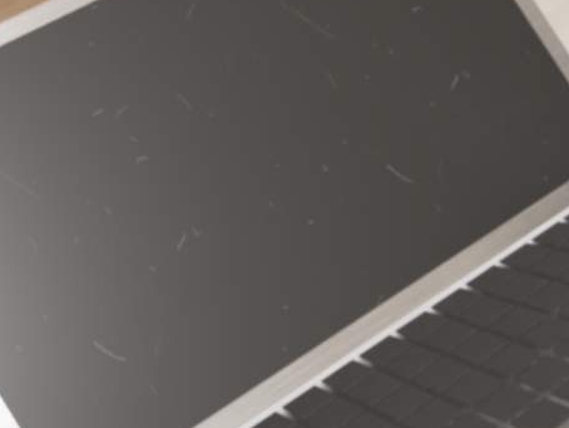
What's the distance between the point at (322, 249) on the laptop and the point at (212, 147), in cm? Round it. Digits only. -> 6
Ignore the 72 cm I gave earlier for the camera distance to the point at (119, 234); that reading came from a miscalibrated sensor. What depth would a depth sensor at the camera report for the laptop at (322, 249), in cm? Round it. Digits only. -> 51
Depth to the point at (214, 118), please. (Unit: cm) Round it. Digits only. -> 51
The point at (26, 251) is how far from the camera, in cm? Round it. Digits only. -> 48
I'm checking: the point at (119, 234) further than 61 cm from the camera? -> No
